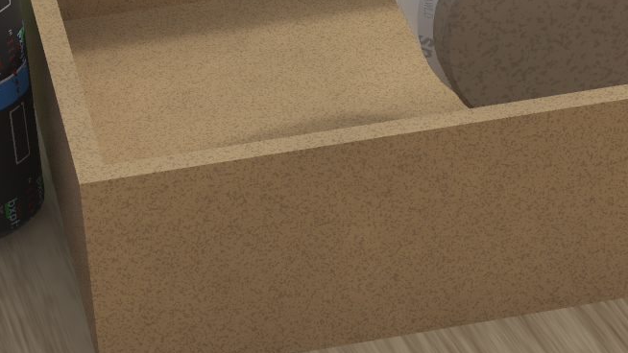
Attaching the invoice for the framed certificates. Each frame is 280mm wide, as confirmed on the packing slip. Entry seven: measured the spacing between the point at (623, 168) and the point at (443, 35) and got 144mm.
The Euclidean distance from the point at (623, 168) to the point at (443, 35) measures 144mm.
